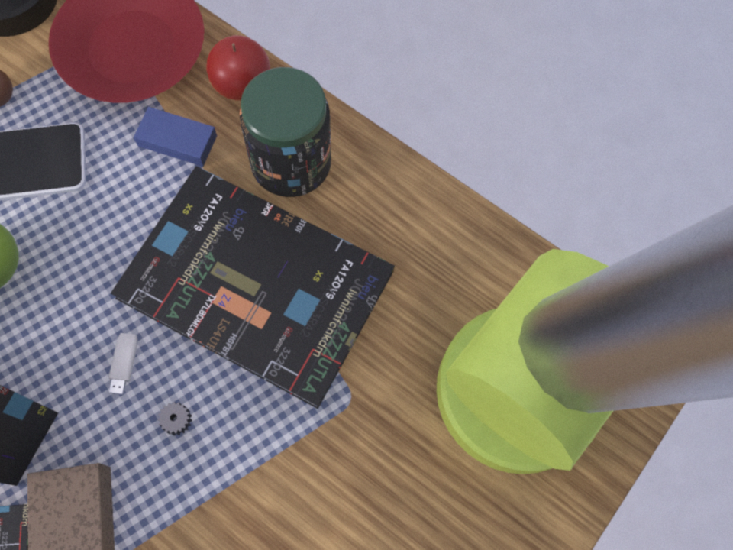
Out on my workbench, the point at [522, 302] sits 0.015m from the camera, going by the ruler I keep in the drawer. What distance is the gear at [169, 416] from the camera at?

About 0.662m from the camera.

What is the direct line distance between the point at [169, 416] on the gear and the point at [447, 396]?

Estimated: 0.237m.

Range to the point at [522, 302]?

I think there's been a mix-up: it looks like 0.549m, not 0.015m.

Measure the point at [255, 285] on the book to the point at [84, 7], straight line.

Just about 0.358m.

